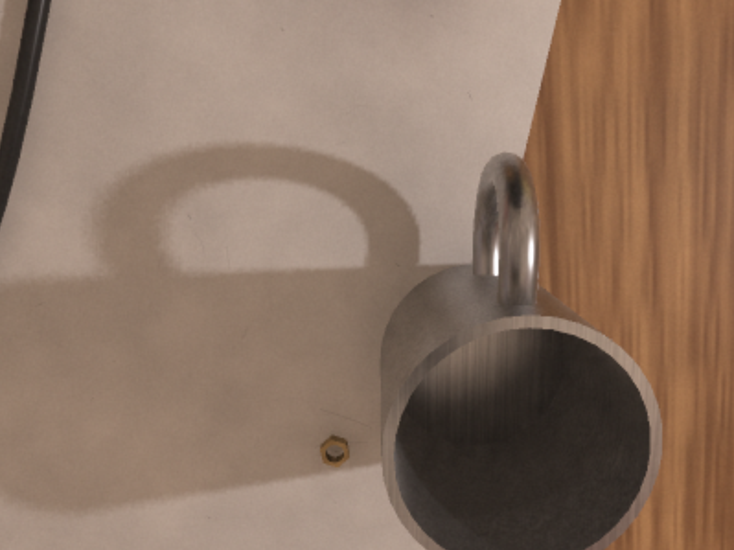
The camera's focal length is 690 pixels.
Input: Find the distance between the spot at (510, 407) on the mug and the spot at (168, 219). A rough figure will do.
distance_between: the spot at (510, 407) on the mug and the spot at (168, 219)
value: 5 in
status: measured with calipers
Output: Using the given value, 5 in.
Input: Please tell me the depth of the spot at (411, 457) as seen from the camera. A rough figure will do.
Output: The camera is 8 in from the spot at (411, 457).
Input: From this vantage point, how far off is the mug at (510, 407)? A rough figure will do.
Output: The camera is 9 in from the mug at (510, 407).
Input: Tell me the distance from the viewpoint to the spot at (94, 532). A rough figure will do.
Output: Depth: 10 in.
